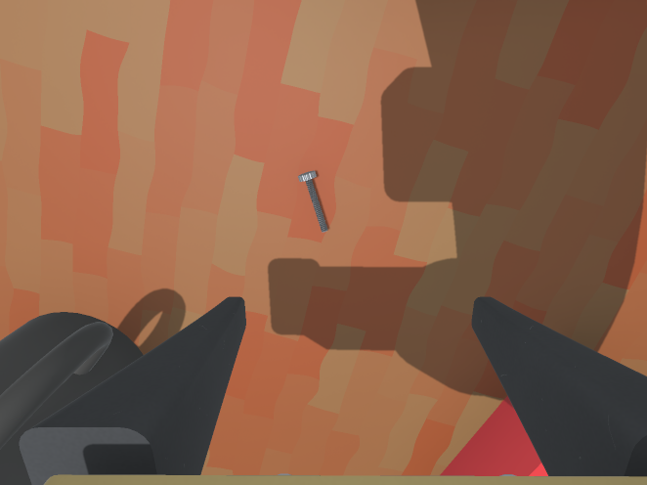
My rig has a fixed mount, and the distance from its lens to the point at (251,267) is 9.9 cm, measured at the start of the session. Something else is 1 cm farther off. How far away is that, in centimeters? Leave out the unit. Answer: 10.9
